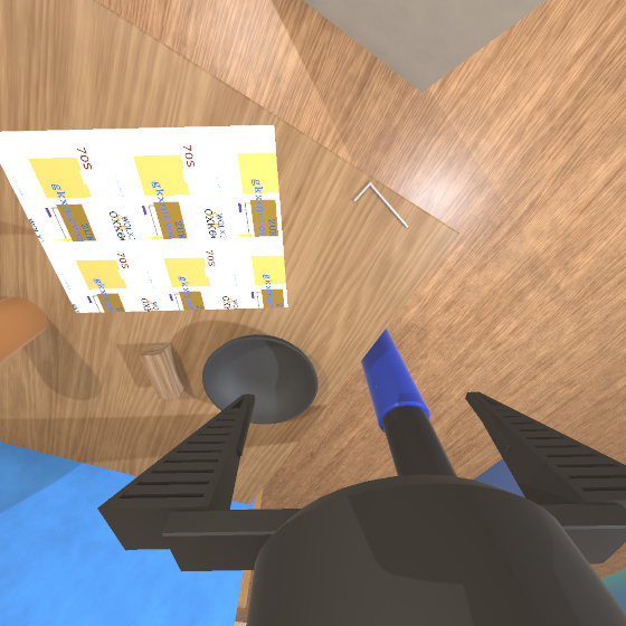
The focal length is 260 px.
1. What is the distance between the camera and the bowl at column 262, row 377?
41.8 cm
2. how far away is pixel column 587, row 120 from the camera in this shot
84.5 cm
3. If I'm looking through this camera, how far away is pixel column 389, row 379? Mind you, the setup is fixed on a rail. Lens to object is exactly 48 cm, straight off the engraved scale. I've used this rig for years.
48 cm
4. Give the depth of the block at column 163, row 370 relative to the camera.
37.5 cm
